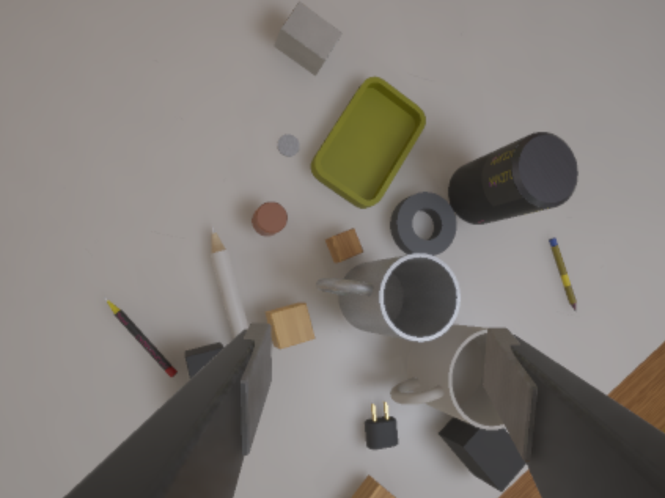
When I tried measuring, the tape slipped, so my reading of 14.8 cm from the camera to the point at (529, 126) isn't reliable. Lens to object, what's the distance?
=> 60.7 cm
